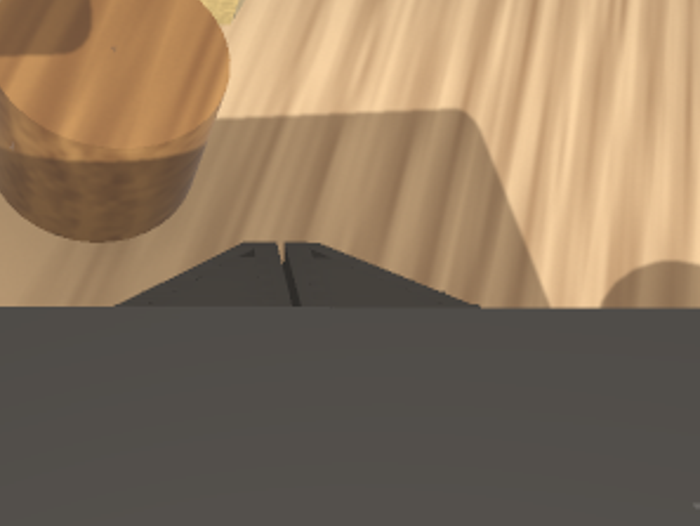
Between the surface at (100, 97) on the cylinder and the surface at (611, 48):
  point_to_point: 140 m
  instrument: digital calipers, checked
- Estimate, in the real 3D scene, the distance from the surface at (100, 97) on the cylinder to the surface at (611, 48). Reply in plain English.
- I think there's been a mix-up: it looks like 136 mm, not 140 m.
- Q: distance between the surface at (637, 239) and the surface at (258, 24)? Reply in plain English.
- ~89 mm
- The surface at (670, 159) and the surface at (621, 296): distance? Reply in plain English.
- It comes to 41 mm.
